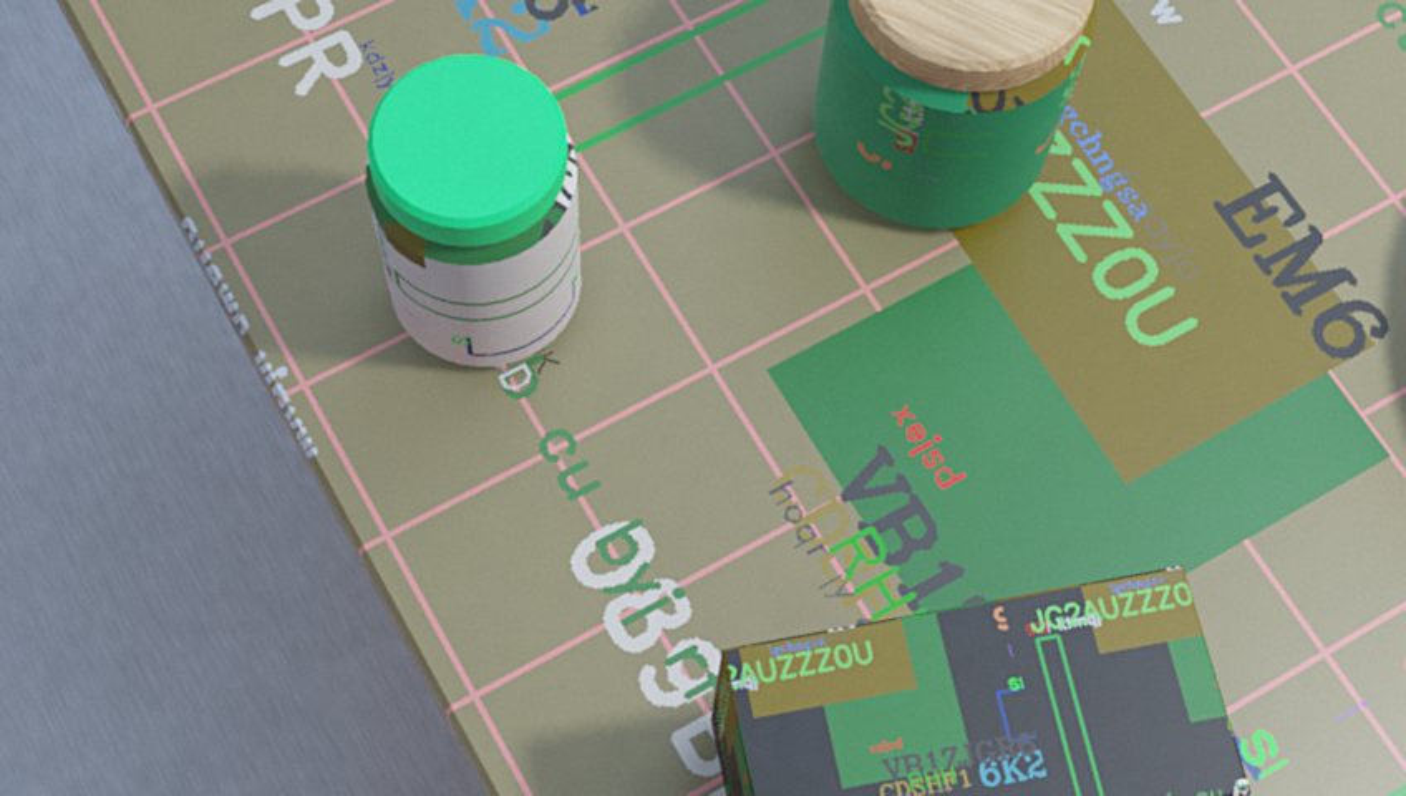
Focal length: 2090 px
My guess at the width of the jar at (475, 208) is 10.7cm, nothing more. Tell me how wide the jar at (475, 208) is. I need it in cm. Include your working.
Depth: about 59.9 cm
Endpoints: (371, 215), (577, 206)
Apparent size = sqrt((577 - 371)^2 + (215 - 206)^2) = 206 px
Real size = depth * apparent size / focal length = 59.9 * 206 / 2090 = 5.9 cm
